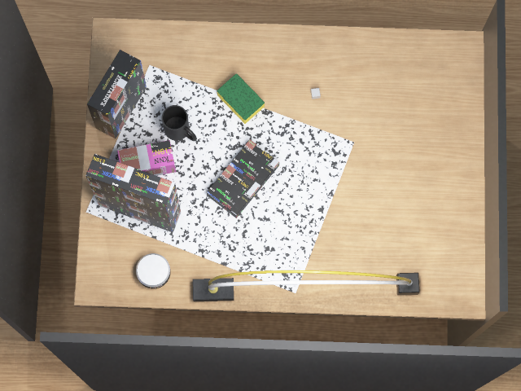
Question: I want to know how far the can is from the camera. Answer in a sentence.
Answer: The depth is 340 cm.

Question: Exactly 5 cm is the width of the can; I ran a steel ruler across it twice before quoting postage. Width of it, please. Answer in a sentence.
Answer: The stated value is 5 cm.

